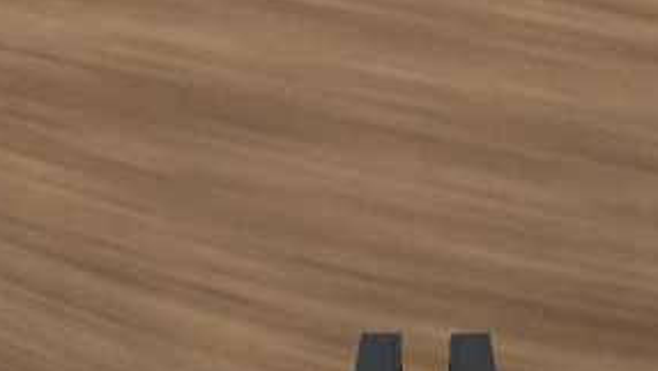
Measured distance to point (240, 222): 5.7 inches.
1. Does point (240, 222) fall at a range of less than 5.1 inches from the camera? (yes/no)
no
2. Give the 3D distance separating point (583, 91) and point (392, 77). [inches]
1.4 inches
